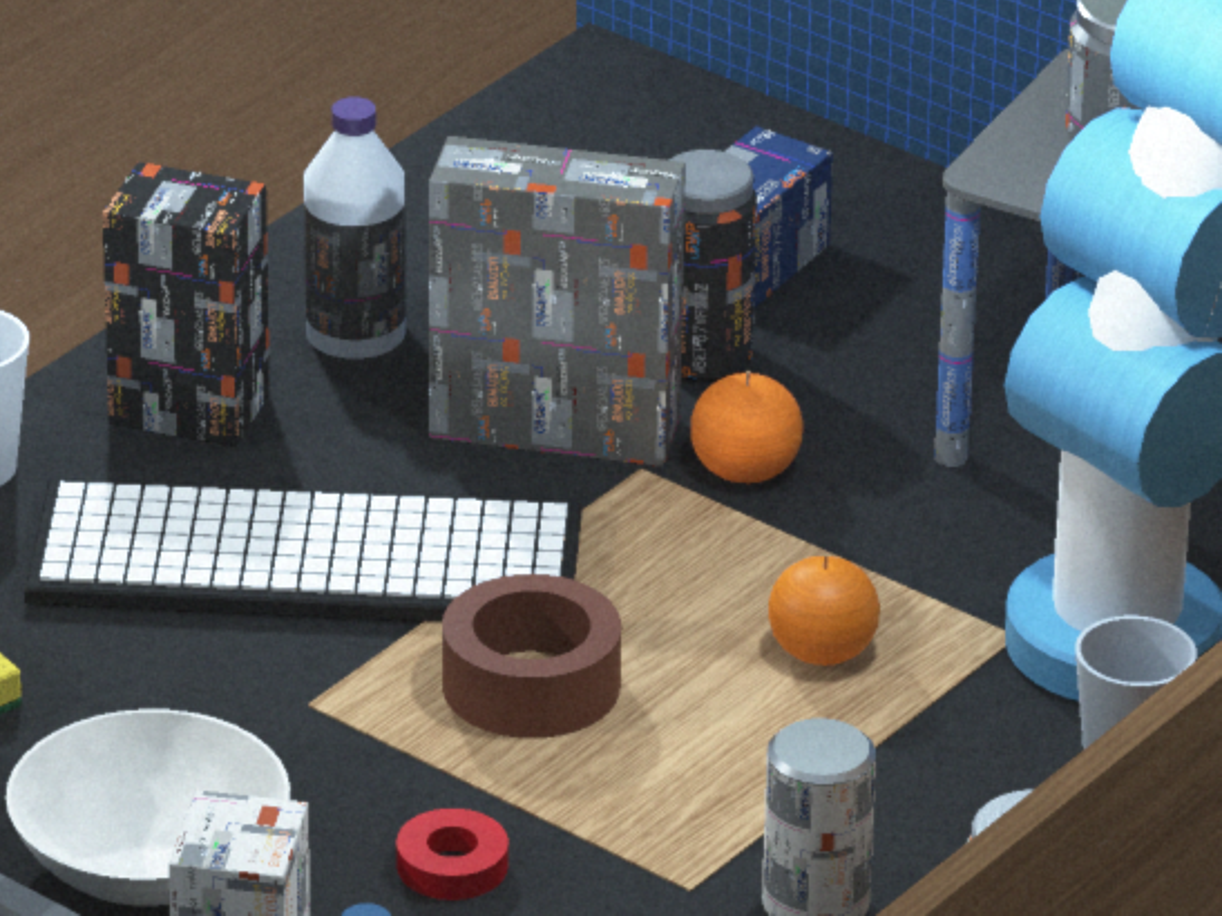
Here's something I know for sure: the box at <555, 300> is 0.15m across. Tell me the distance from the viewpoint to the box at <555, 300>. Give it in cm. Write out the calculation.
Actual span ≈ 15.0 cm (given)
Endpoints: (429, 298), (681, 304)
Span in the image = √((681 - 429)² + (304 - 298)²) = 252 px
Focal length ≈ 7030 px
Depth = focal length × actual span / span in the image = 7030 × 15.0 / 252 = 418.5 cm
